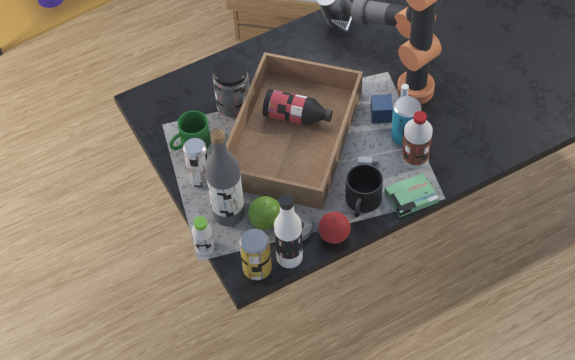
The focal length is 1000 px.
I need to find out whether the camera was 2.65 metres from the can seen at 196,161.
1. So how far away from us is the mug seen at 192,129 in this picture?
2.51 metres
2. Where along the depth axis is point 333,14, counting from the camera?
2.61 metres
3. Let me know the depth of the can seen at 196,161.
2.32 metres
